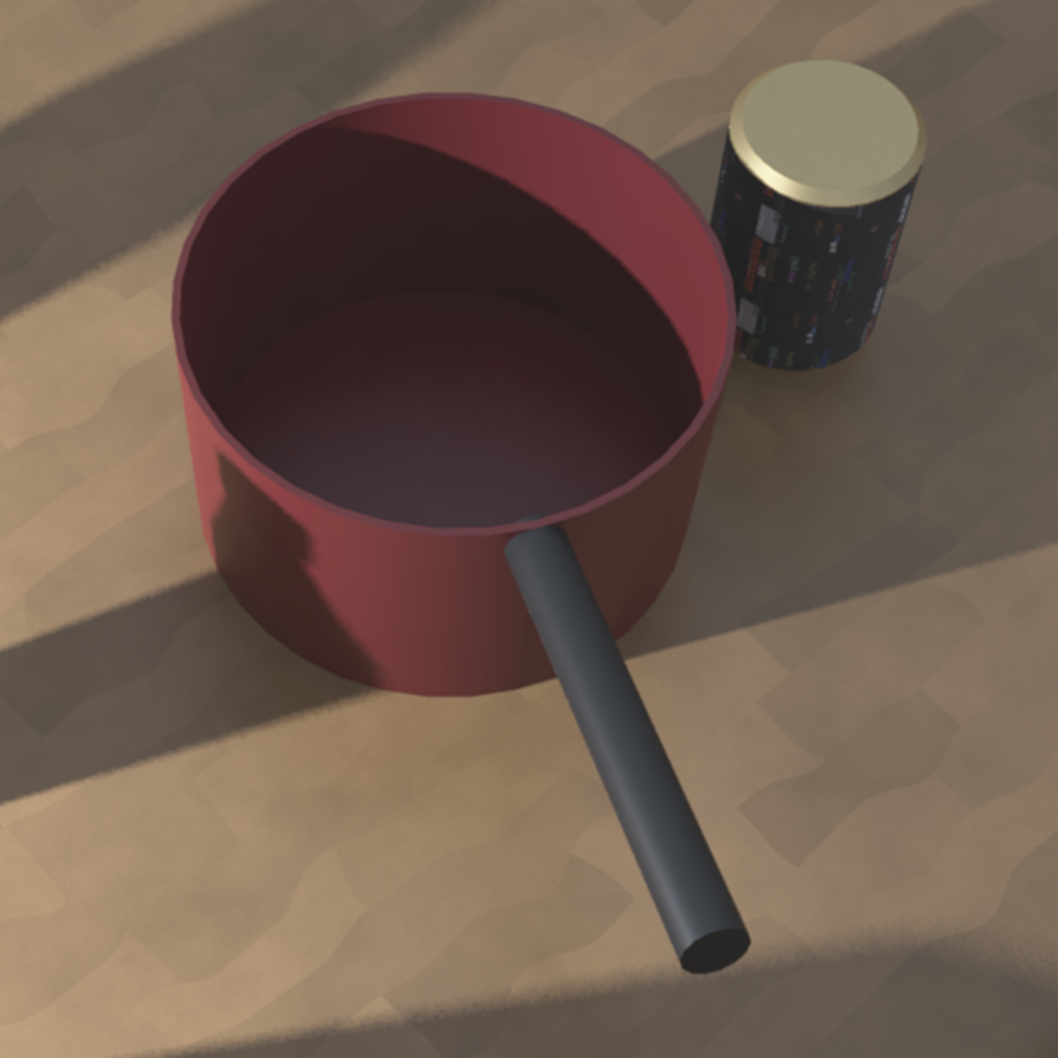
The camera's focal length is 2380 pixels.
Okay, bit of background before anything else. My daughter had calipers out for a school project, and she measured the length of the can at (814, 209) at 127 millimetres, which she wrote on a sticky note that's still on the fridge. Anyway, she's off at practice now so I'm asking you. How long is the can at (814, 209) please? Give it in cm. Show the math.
Physical size: about 12.7 cm, as given
There's nothing to calculate: the length is 12.7 cm.
